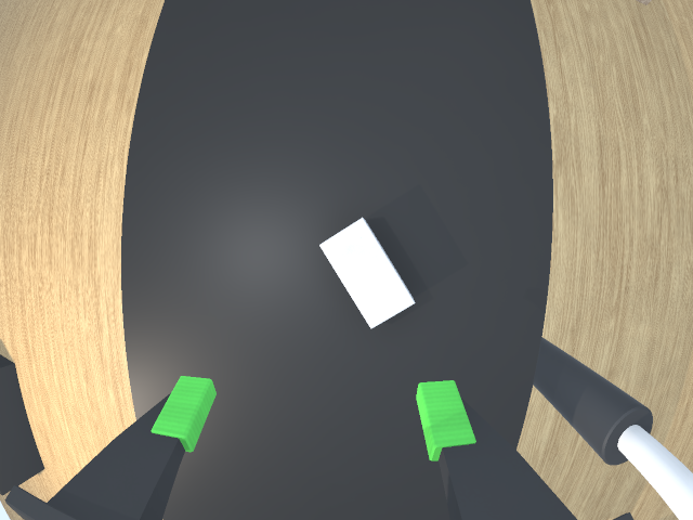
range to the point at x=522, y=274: 12.3 in.
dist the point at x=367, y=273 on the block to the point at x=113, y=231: 54.8 in.
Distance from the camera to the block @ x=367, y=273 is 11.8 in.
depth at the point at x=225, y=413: 14.3 in.
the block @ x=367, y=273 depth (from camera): 11.8 in.
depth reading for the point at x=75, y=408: 52.6 in.
